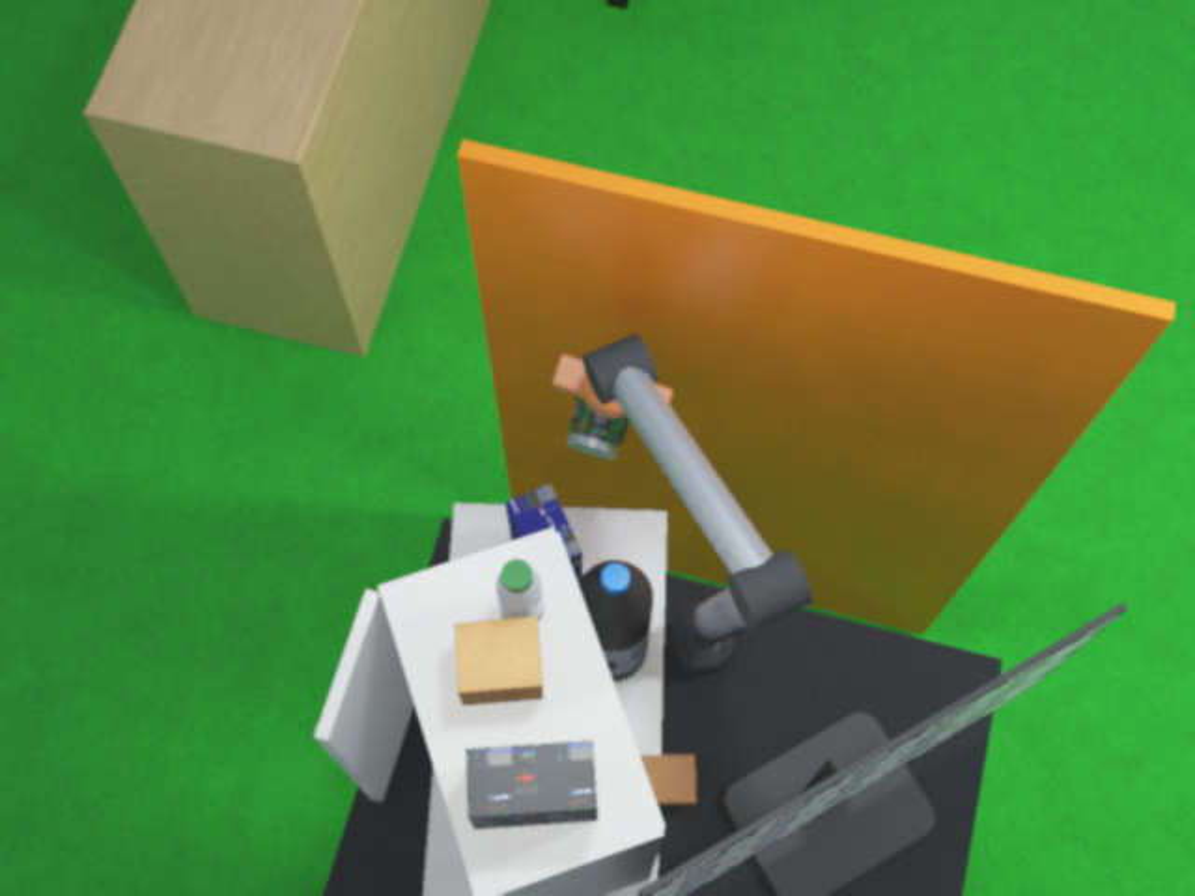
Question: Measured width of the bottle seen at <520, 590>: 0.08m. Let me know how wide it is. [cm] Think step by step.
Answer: True span = 8.0 cm (as stated)
No estimate is needed, so the answer is 8.0 cm.
